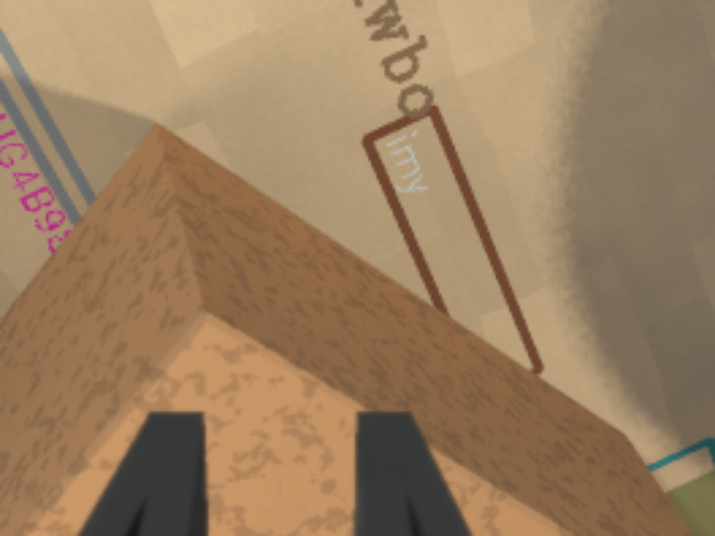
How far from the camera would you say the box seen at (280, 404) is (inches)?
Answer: 6.7
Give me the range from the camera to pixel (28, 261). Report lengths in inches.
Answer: 8.5
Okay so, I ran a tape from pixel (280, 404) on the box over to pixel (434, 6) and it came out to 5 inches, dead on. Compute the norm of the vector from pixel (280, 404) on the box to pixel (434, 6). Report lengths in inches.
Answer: 5
